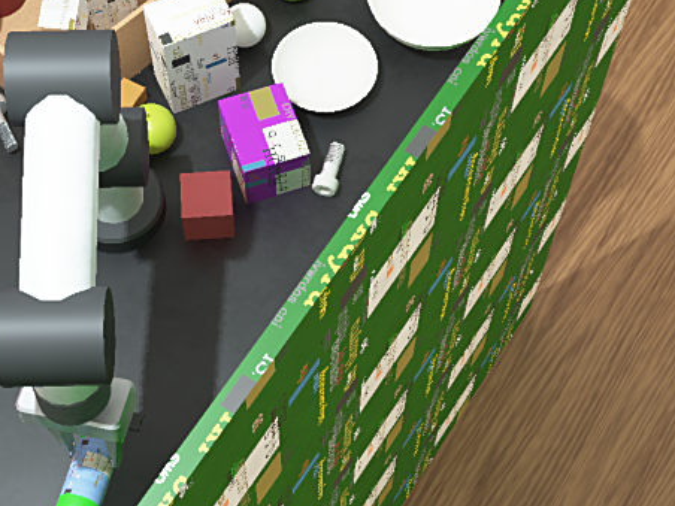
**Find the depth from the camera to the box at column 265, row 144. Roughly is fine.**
1.9 meters.

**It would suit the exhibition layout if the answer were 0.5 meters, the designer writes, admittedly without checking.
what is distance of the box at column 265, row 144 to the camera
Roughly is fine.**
1.9 meters.

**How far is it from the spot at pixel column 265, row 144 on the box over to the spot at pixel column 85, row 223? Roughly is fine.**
0.5 meters.

